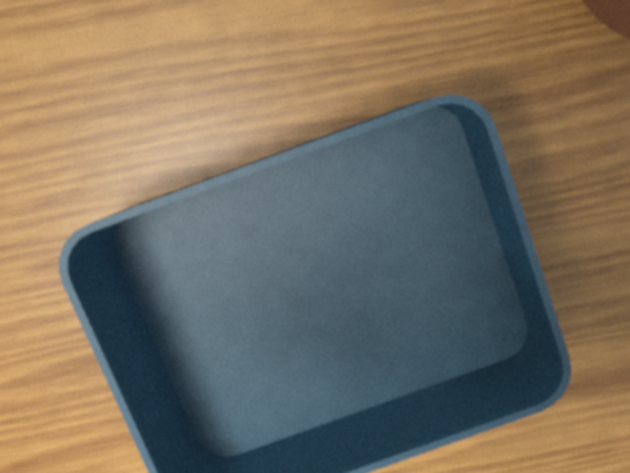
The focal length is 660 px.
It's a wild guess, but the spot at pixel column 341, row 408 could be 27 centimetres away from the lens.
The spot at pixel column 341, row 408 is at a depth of 21 centimetres.
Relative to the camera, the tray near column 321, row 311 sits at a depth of 21 centimetres.
